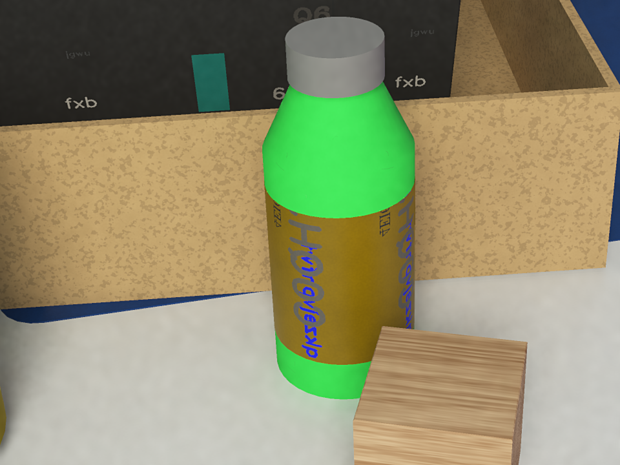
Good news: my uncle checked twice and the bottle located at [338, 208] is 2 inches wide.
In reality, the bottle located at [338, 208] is 2 inches wide.
